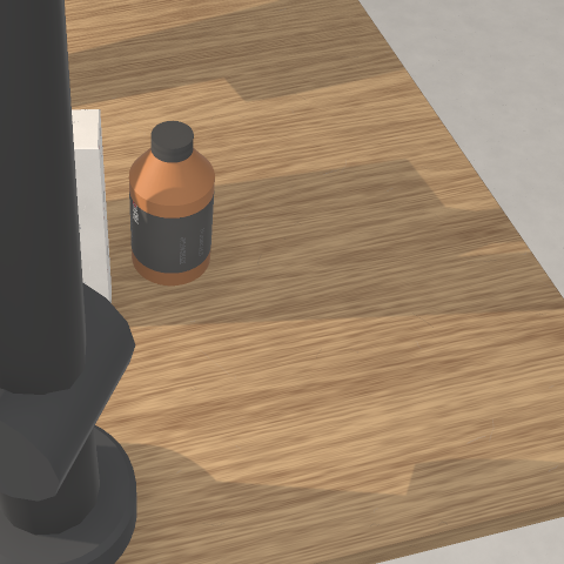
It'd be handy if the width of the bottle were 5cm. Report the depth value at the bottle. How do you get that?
Real size ≈ 6.1 cm
Edge pixels: (129, 203), (213, 203)
Size in pixels = 213 − 129 = 84 px
Focal length ≈ 950 px
Depth = focal length × real size / size in pixels = 950 × 6.1 / 84 = 69.0 cm
